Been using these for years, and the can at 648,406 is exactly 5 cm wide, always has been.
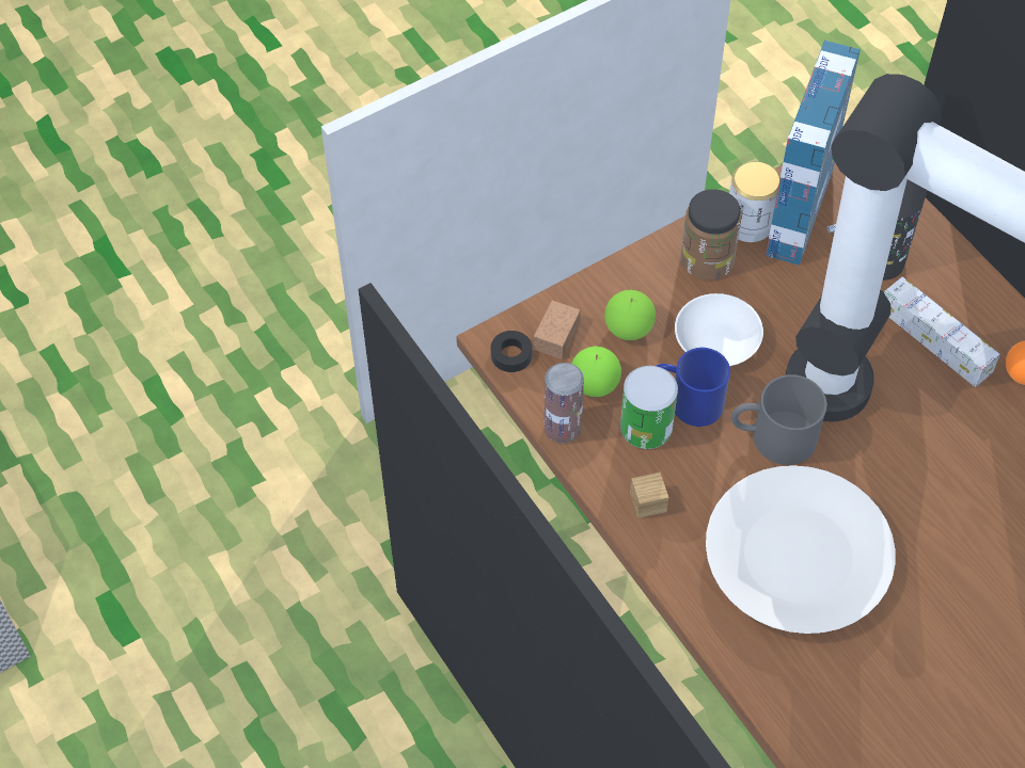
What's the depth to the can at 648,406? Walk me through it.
Real size = 5.0 cm (as stated)
Edge pixels: (623, 405), (674, 409)
Size in the image = sqrt((674 - 623)^2 + (409 - 405)^2) = 51 px
Focal length ≈ 1800 px
Depth = focal length * real size / size in the image = 1800 * 5.0 / 51 = 176.5 cm
